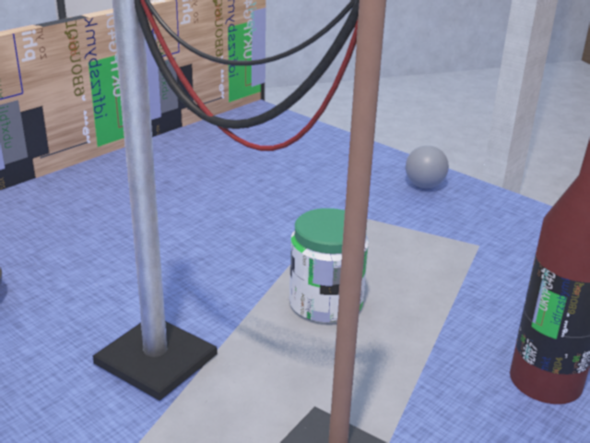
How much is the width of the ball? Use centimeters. 6.4
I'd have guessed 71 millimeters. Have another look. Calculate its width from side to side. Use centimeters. 6.4
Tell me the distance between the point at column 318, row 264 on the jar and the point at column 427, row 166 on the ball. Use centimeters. 37.6
